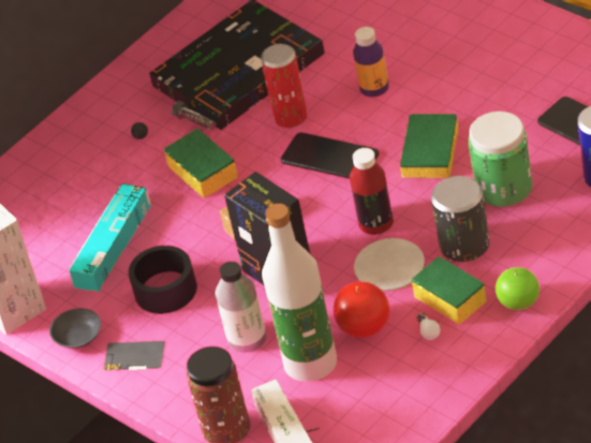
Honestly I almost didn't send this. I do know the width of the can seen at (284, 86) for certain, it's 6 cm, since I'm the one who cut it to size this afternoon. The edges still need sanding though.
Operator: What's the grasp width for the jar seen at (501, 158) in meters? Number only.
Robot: 0.09
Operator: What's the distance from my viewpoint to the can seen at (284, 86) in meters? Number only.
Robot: 4.39
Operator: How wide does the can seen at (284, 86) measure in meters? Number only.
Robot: 0.06
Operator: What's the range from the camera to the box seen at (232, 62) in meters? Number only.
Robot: 4.56
